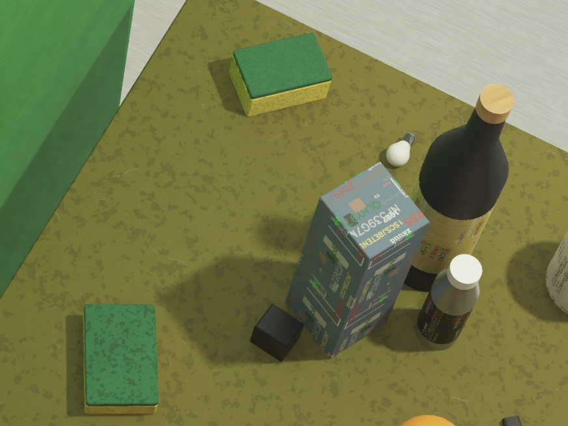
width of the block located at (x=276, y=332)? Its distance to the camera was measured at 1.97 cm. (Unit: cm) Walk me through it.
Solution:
1.97 cm can't be right, so I'll go by the picture.
Distance from the camera ≈ 197.1 cm
Edges: (259, 321), (294, 344)
Size in pixels = √((294 - 259)² + (344 - 321)²) = 42 px
Focal length ≈ 2120 px
Actual size = distance from the camera · size in pixels / focal length = 197.1 · 42 / 2120 = 3.9 cm
